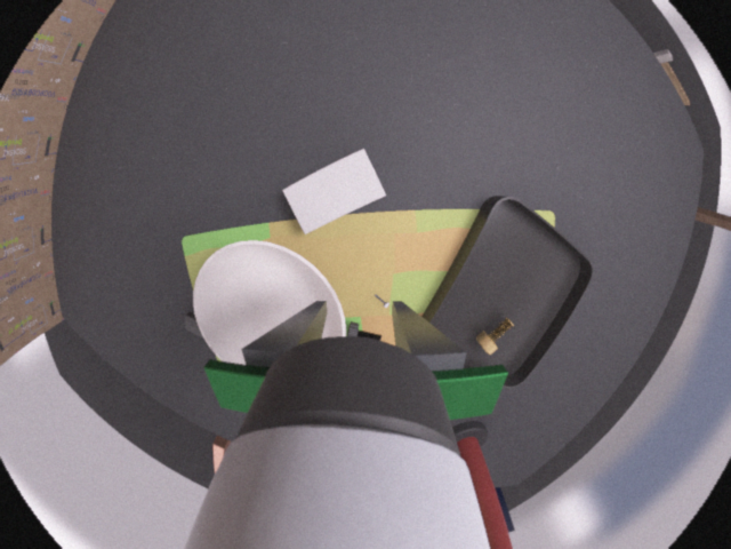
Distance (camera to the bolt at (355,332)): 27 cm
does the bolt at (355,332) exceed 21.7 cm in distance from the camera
Yes
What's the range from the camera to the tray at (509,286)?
27.2 cm
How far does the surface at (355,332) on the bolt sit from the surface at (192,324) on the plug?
22.3 cm
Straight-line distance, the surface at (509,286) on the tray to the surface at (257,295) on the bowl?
29.9 cm
